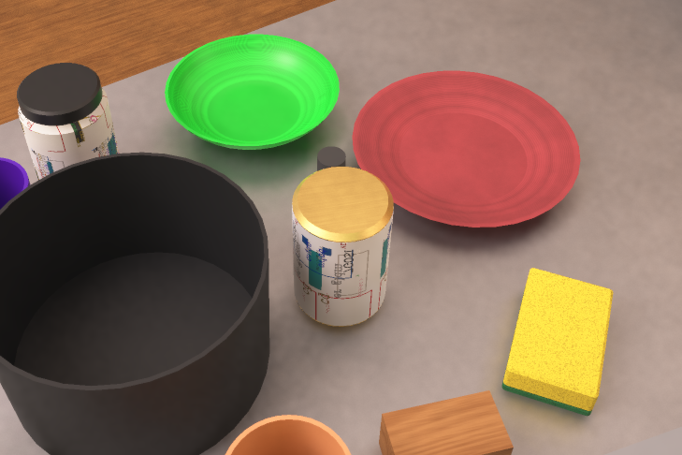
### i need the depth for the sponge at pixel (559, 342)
about 0.632 metres

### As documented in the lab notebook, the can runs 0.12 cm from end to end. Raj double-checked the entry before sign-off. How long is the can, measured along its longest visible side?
About 0.125 metres, going by the photo. Is 0.12 cm a typo?

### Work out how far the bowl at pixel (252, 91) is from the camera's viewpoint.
about 0.875 metres

